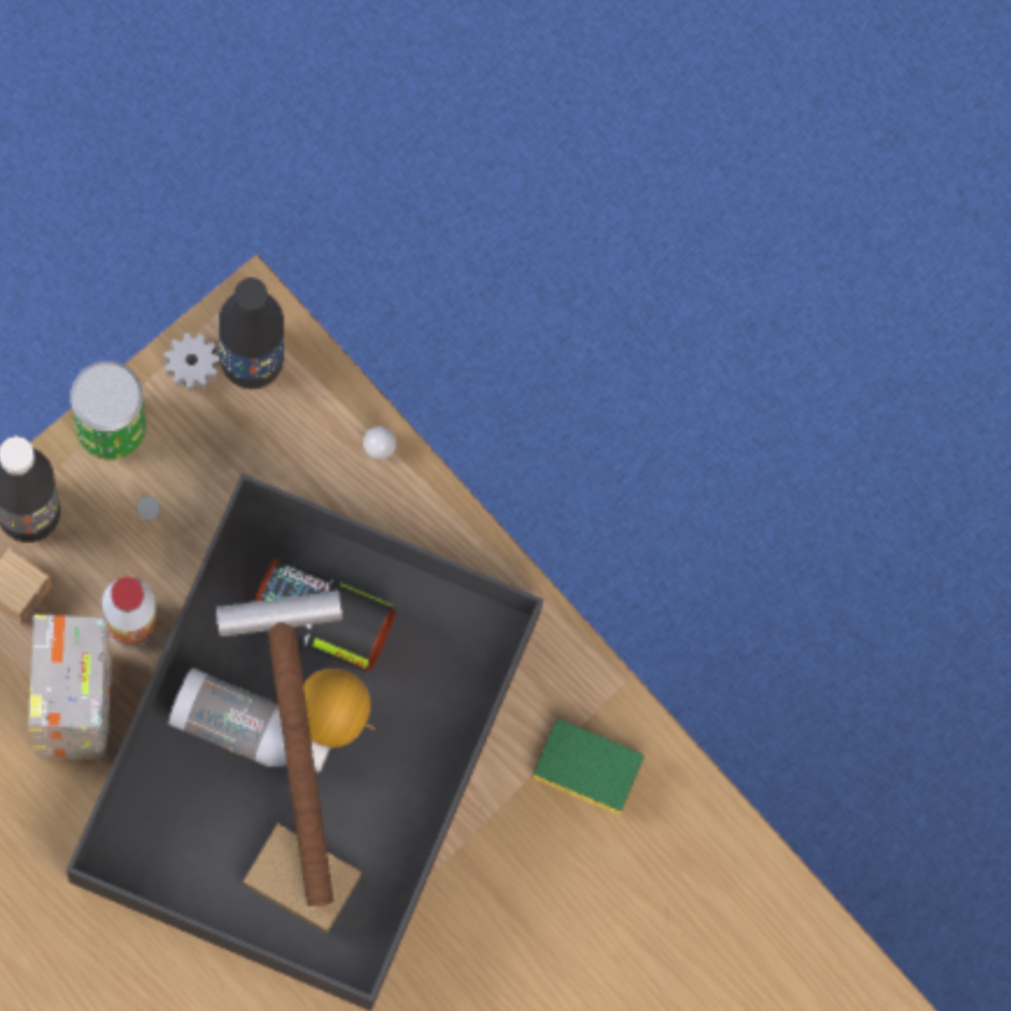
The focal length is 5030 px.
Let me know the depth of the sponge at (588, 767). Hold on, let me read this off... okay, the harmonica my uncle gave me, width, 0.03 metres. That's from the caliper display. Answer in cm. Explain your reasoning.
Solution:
Actual size ~ 6.0 cm
Edges: (575, 796), (601, 736)
Size in the image = sqrt((601 - 575)**2 + (796 - 736)**2) = 65 px
Distance = focal length * actual size / size in the image = 5030 * 6.0 / 65 = 464.3 cm
